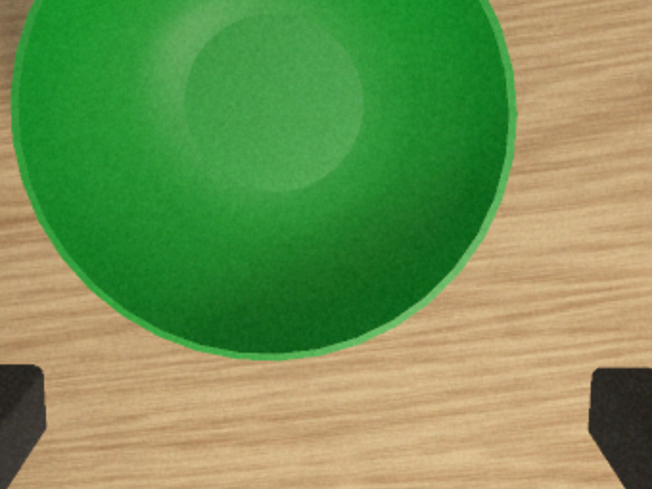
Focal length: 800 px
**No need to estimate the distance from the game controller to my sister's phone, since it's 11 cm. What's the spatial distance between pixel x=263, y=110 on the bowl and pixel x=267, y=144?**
1.5 cm

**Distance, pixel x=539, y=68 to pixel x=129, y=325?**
22.2 cm

